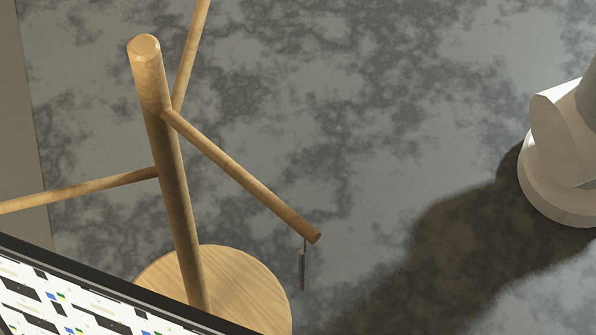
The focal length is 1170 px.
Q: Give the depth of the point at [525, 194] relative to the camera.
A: 108.8 centimetres
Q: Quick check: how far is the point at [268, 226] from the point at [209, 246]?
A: 6 centimetres
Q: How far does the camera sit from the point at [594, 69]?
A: 91.9 centimetres
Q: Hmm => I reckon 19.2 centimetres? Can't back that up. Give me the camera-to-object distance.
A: 91.9 centimetres
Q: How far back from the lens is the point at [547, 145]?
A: 102.1 centimetres
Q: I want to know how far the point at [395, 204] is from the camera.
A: 109 centimetres
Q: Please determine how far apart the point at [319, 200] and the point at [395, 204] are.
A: 7.1 centimetres
